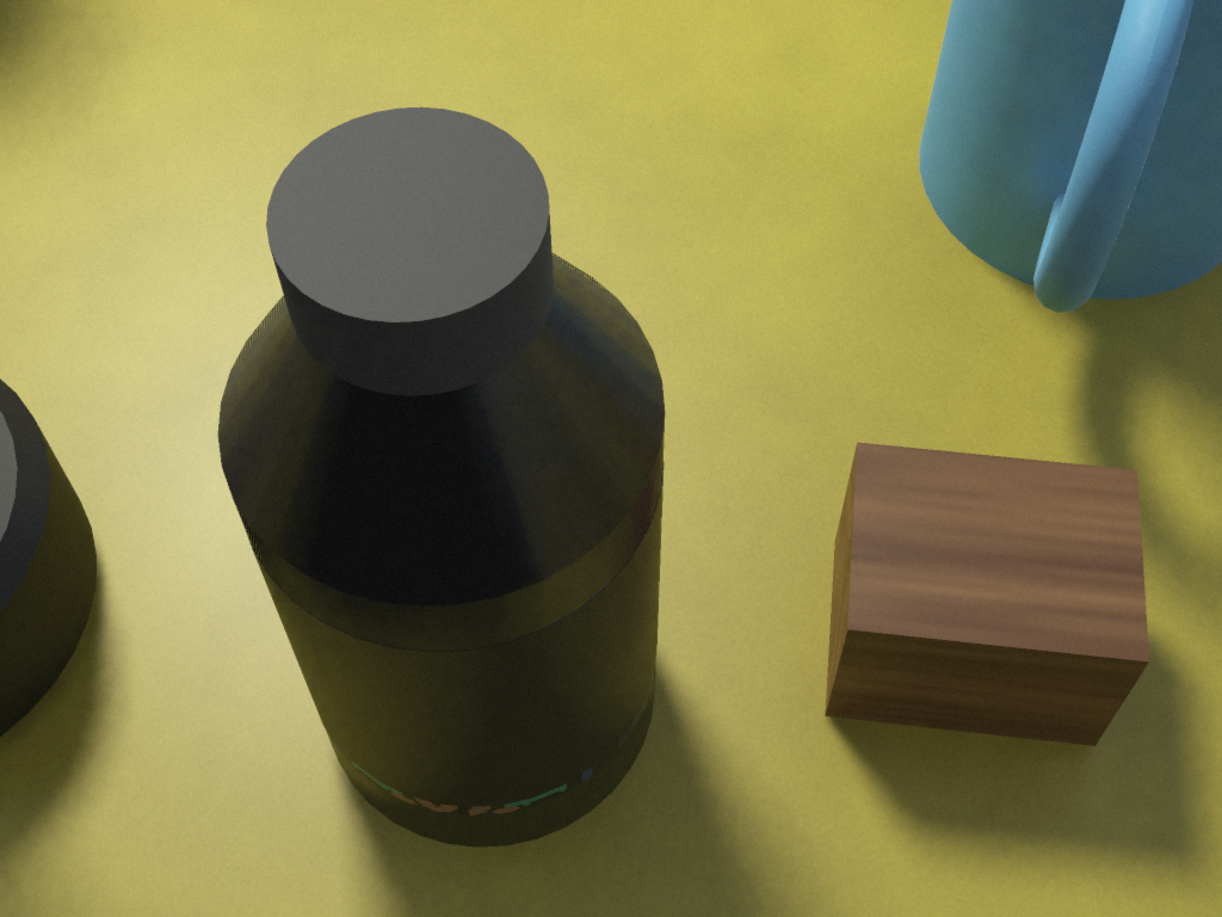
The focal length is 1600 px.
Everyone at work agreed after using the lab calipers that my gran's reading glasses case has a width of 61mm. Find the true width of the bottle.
about 54mm

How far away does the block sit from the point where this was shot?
about 244mm

